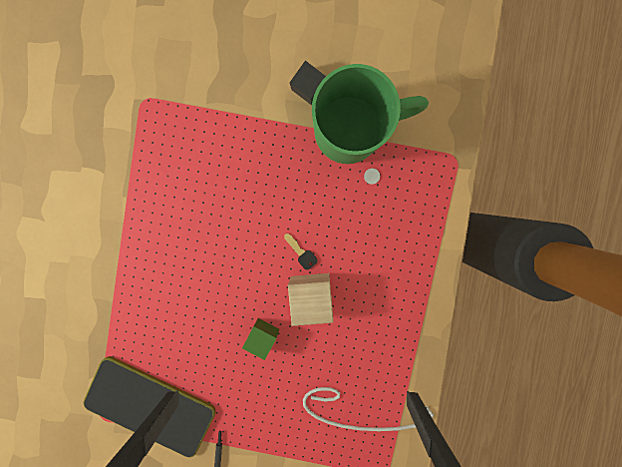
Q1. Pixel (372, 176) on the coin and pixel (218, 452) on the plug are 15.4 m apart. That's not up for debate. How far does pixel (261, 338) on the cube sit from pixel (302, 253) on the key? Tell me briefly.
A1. Just about 4.3 inches.

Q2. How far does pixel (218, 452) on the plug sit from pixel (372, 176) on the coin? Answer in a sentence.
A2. 15.4 m can't be right. It looks like about 15.4 inches.

